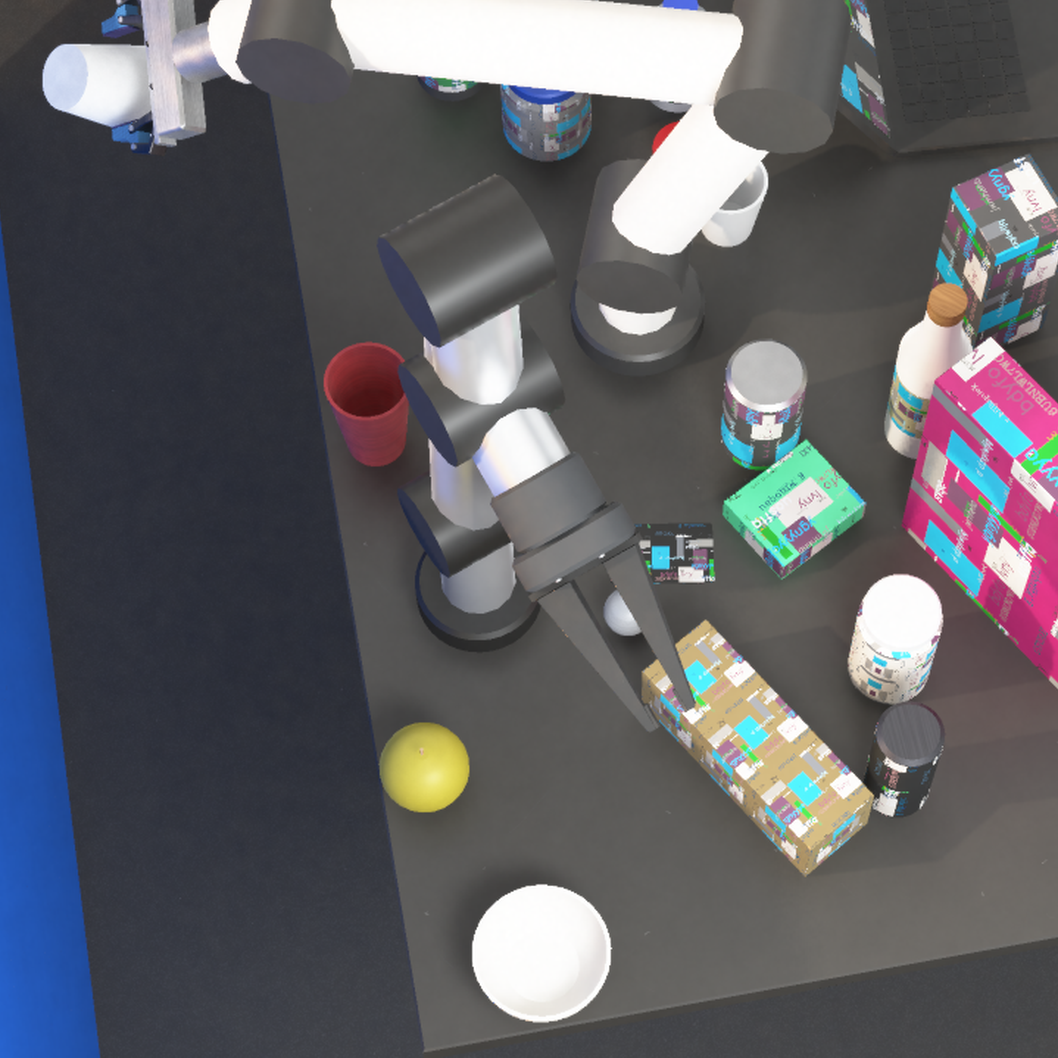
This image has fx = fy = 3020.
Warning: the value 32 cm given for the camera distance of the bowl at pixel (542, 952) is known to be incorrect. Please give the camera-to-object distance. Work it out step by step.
Physical size ≈ 10.7 cm
Edges: (473, 954), (609, 954)
Size in the image = 609 − 473 = 136 px
Depth = focal length × physical size ÷ size in the image = 3020 × 10.7 ÷ 136 = 237.6 cm
